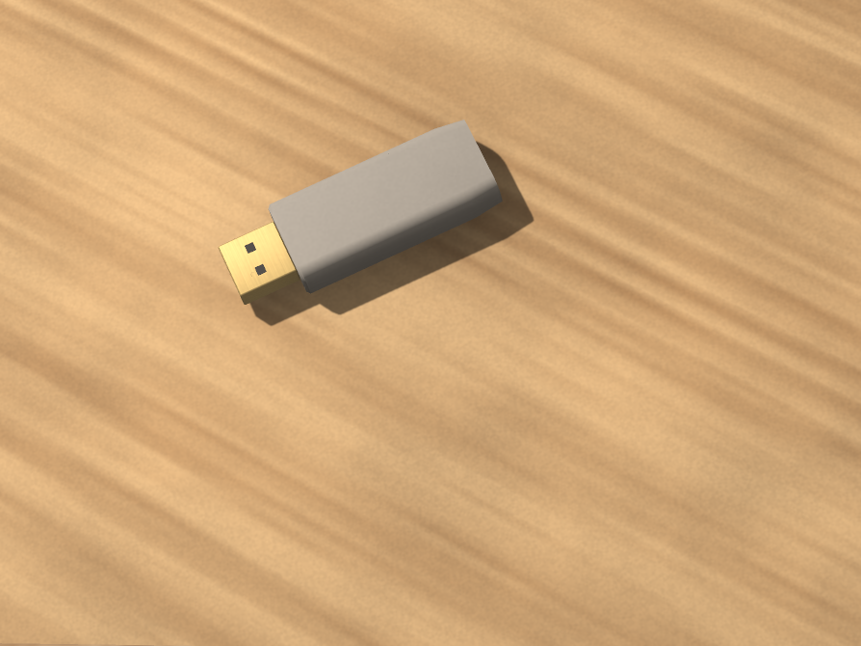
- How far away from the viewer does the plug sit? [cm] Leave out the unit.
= 69.8
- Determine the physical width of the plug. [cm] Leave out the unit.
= 1.9
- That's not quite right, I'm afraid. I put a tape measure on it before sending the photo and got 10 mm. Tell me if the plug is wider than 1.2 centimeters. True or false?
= false
